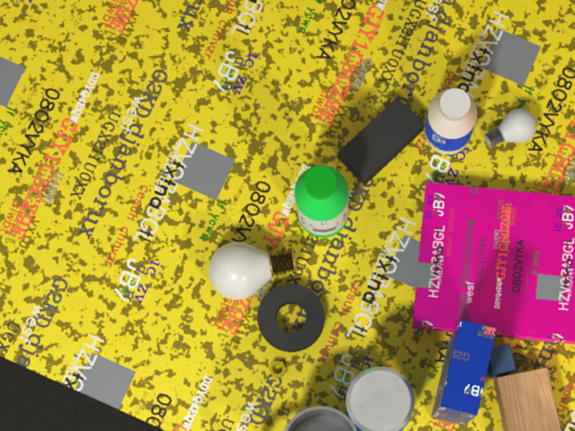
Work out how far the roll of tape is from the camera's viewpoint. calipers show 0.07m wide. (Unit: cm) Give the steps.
Actual size ≈ 7.0 cm, as given
Opposite edges: (257, 317), (324, 317)
Size in pixels = 324 - 257 = 67 px
Focal length ≈ 1550 px
Depth = focal length × actual size / size in pixels = 1550 × 7.0 / 67 = 161.9 cm
